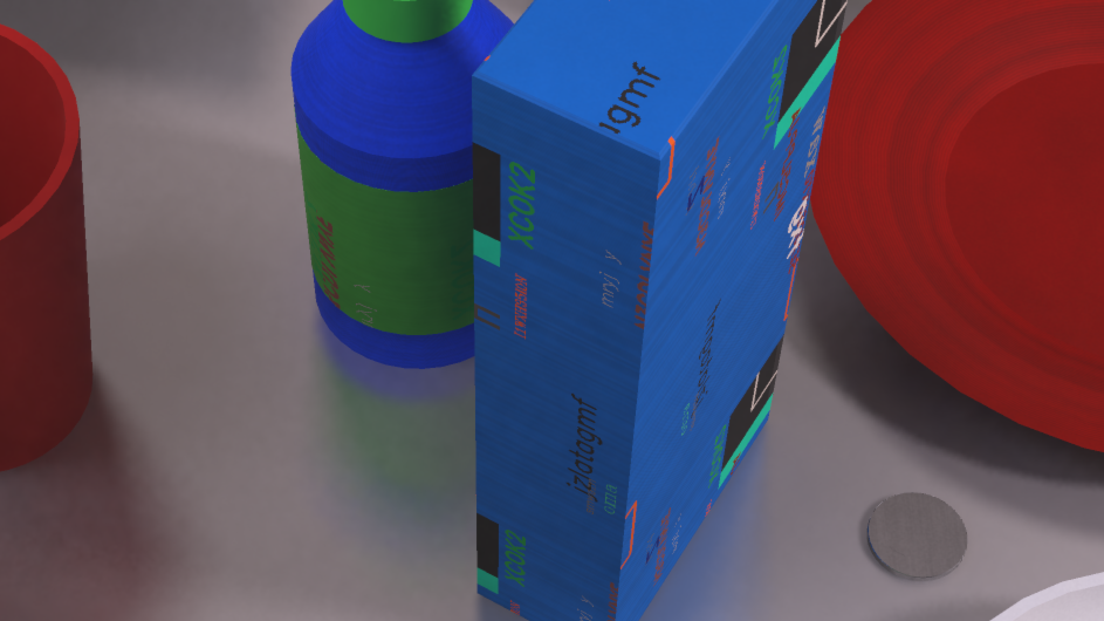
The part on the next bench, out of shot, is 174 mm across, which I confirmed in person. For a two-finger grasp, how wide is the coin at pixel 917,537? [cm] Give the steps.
Distance ≈ 54.0 cm
Opposite edges: (869, 520), (964, 552)
Size in pixels = √((964 - 869)² + (552 - 520)²) = 100 px
Focal length ≈ 2160 px
Real size = distance · size in pixels / focal length = 54.0 · 100 / 2160 = 2.5 cm
